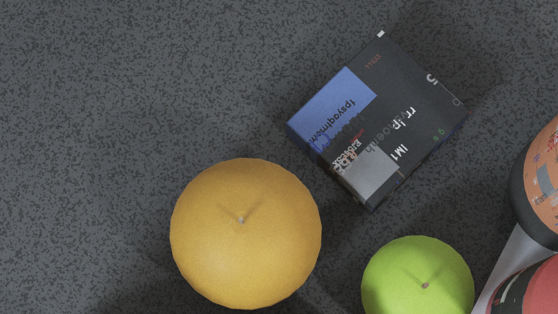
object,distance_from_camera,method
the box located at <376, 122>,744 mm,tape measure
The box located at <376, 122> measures 112 mm across.
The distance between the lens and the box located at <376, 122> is 744 mm.
